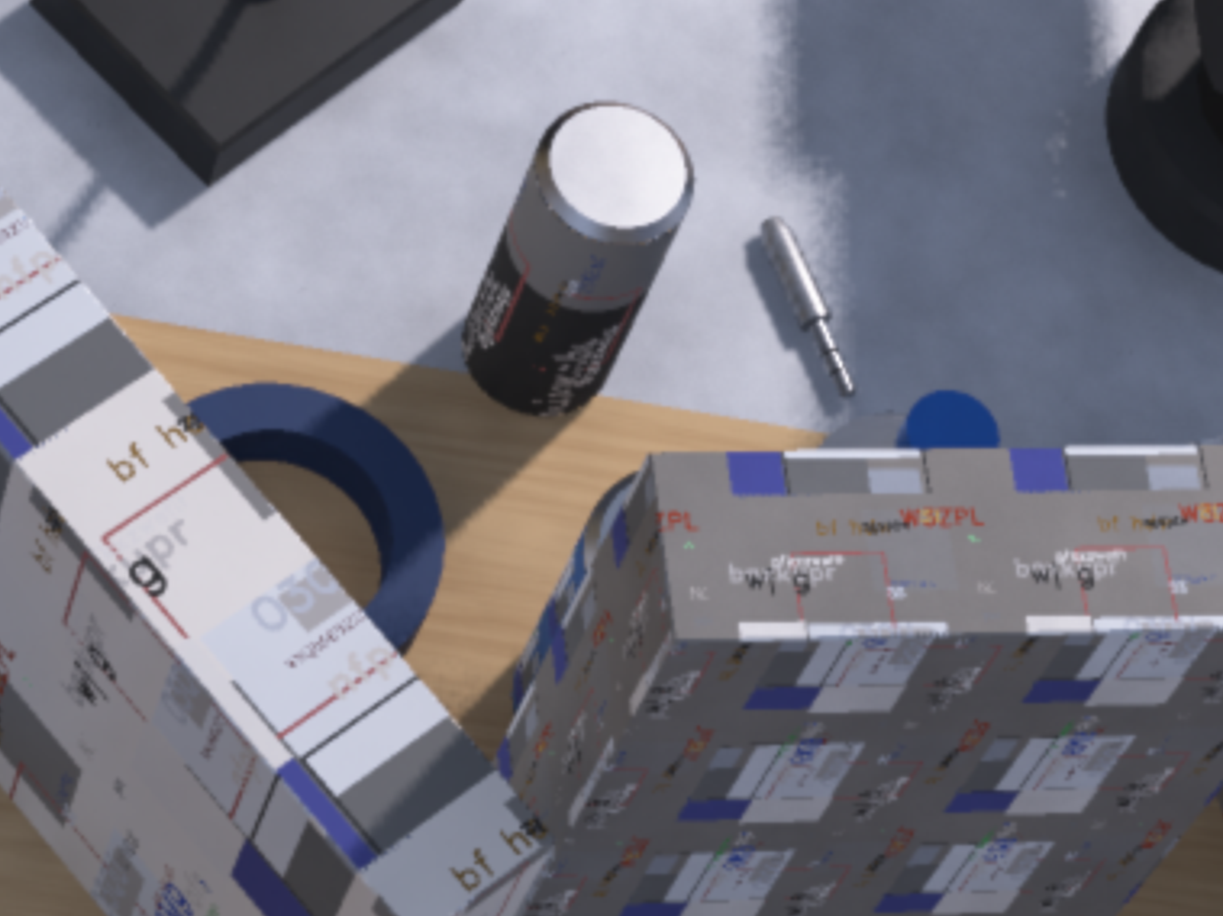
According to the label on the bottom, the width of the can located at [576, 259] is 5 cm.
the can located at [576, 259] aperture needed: 5 cm
